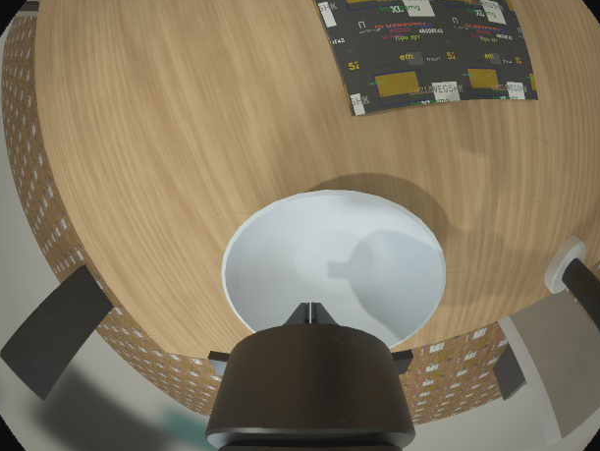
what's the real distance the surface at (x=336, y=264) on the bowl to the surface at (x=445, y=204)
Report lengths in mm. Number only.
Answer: 112
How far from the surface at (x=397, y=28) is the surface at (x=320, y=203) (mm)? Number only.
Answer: 135
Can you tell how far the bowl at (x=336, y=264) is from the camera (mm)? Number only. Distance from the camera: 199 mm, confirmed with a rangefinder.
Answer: 199
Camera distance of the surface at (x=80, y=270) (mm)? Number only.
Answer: 1347
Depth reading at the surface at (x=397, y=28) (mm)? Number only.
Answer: 93
